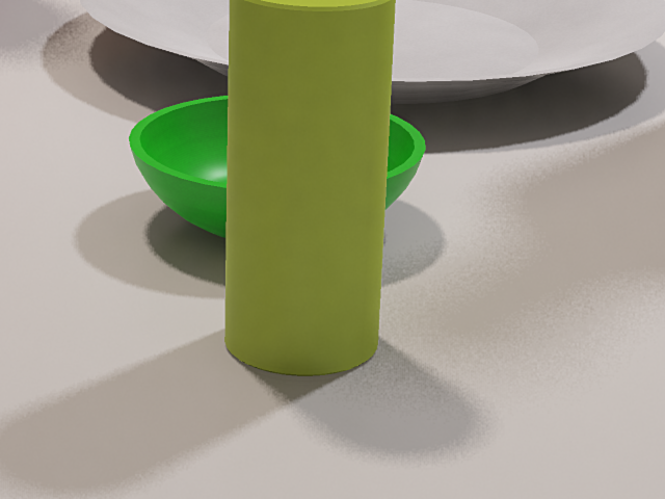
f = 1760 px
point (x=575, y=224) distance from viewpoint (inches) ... 19.6
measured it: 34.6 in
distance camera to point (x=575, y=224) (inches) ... 34.6
